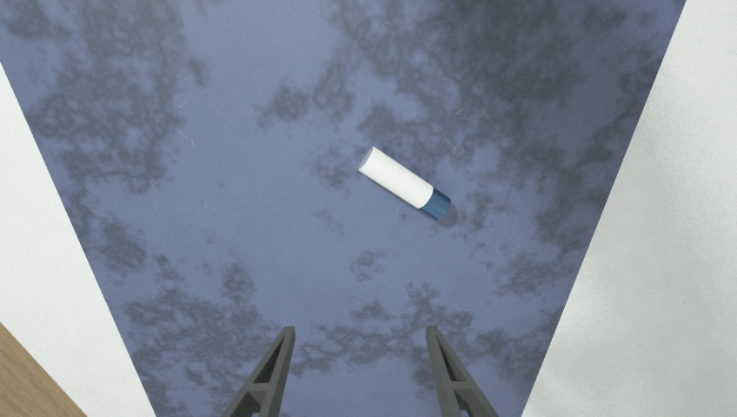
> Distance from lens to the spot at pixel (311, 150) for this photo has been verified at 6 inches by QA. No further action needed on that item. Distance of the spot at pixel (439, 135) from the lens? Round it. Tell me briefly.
6 inches from the camera.
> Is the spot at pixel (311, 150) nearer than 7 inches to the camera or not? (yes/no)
Yes
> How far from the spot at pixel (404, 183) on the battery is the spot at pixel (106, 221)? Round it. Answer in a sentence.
I get 7 inches.
